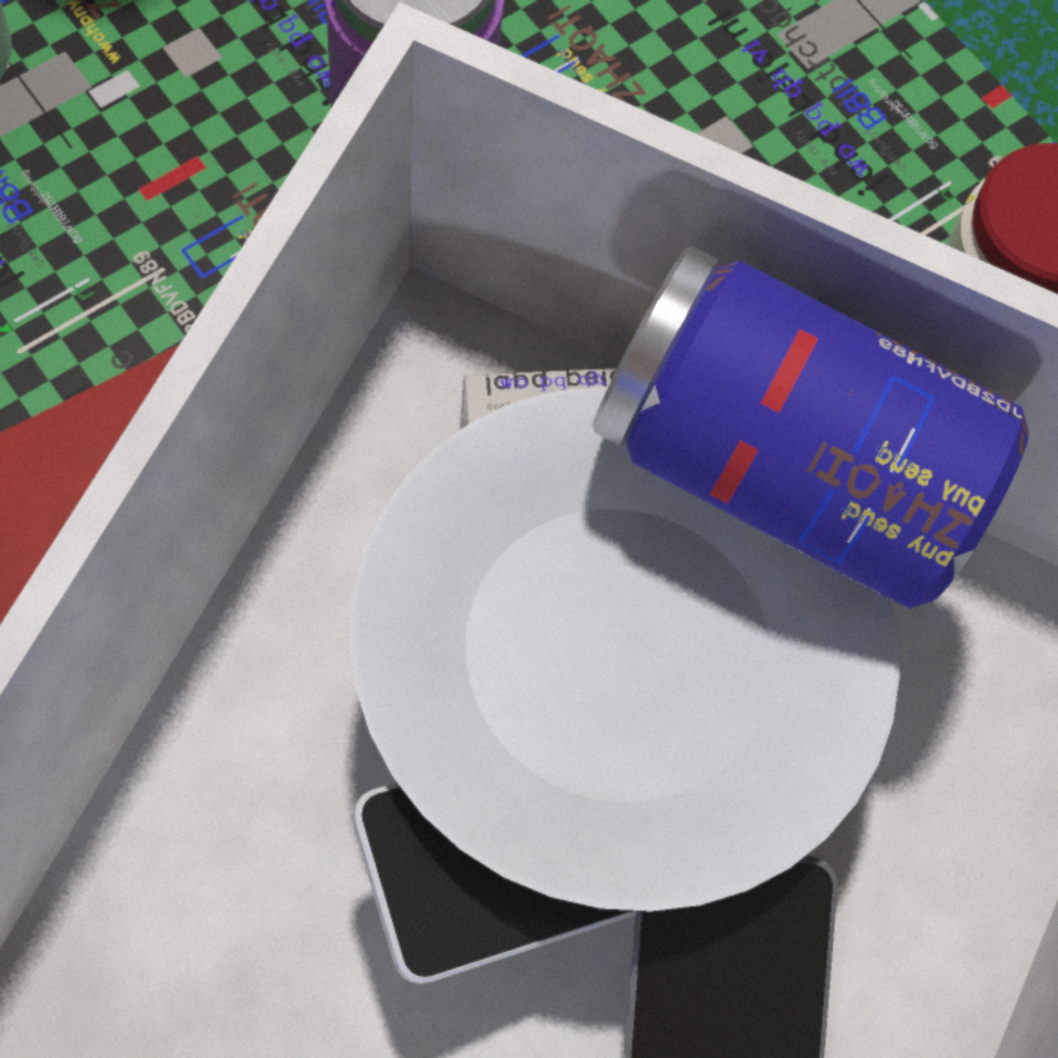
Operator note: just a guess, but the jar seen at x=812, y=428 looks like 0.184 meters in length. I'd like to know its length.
0.142 meters
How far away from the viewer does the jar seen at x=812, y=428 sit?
0.698 meters
